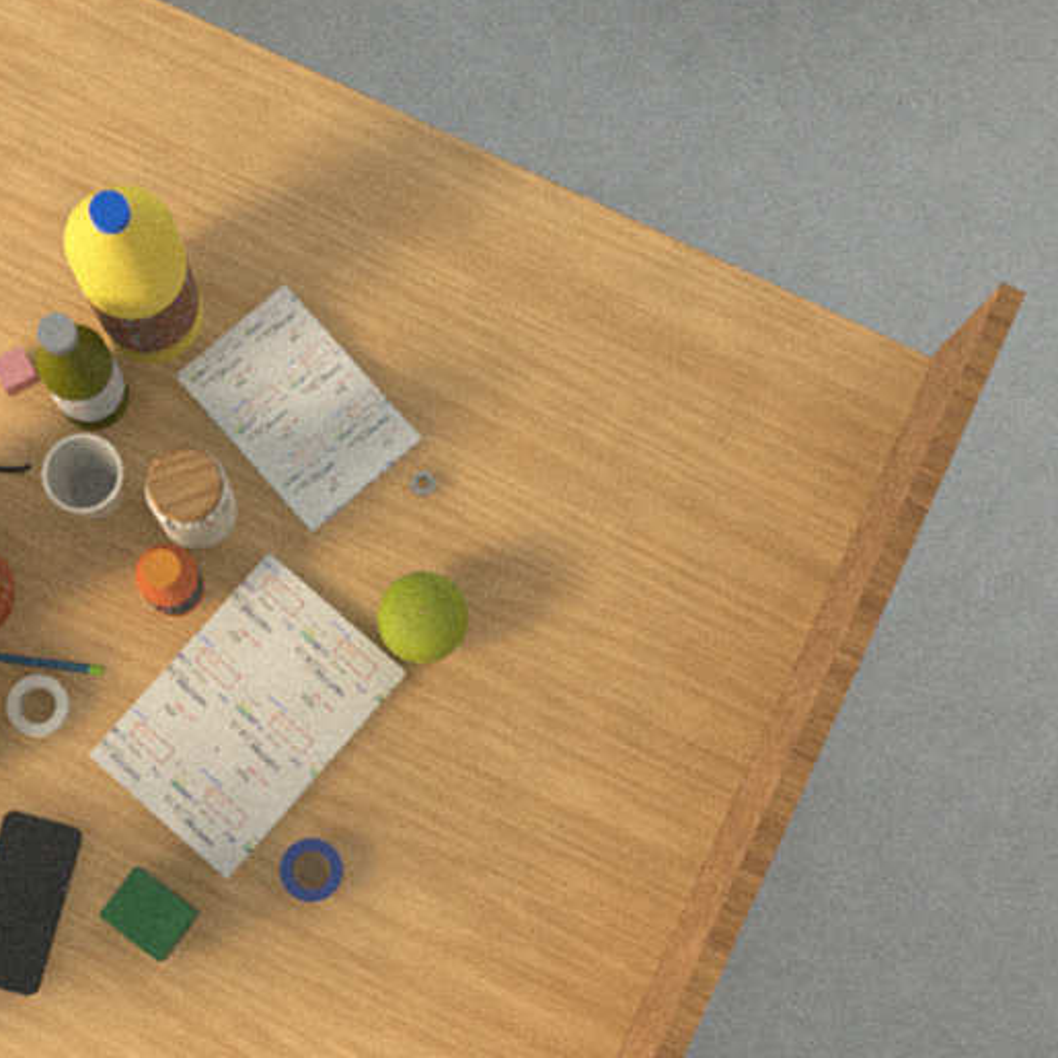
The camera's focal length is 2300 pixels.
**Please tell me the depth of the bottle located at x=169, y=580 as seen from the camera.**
It's roughly 1.85 m from the lens.

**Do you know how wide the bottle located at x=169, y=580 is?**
Around 0.05 m, I'd say.

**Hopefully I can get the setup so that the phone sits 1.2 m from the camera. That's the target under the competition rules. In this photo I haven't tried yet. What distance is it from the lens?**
Roughly 1.9 m from the viewpoint.

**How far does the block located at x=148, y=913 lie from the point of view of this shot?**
Estimated at 1.85 m.

